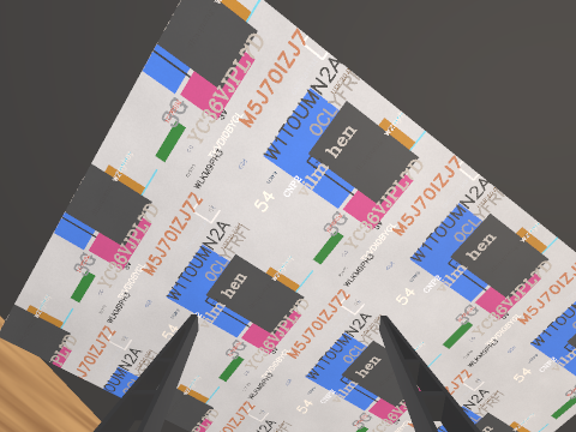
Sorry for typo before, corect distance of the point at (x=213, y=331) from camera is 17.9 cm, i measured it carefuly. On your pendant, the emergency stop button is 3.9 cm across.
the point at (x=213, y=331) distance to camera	17.9 cm
